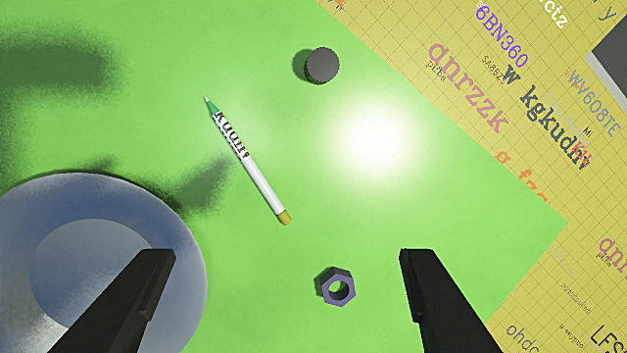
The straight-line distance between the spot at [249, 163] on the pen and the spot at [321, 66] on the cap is 9 centimeters.
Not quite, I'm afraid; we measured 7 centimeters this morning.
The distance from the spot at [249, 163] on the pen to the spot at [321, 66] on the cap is 7 centimeters.
